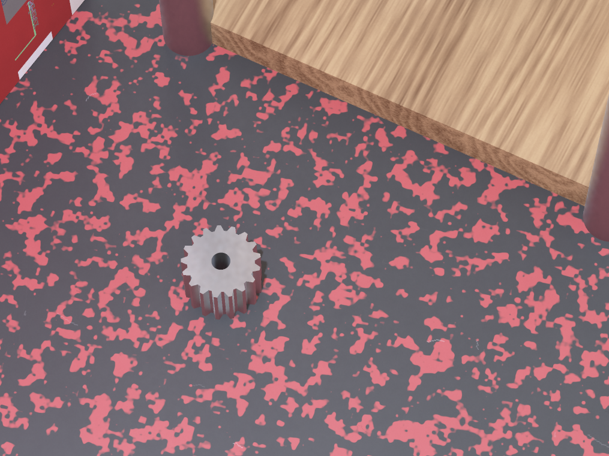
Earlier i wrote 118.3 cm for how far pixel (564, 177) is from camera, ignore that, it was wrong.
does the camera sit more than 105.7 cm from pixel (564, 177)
Nope.
